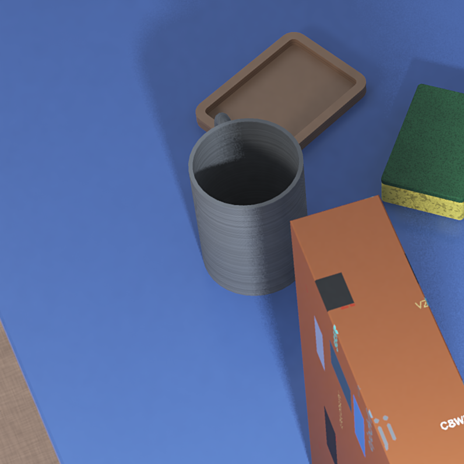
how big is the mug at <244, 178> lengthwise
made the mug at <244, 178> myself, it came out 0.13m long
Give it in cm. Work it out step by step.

Actual size ≈ 13.0 cm, as given
Answer: 13.0 cm
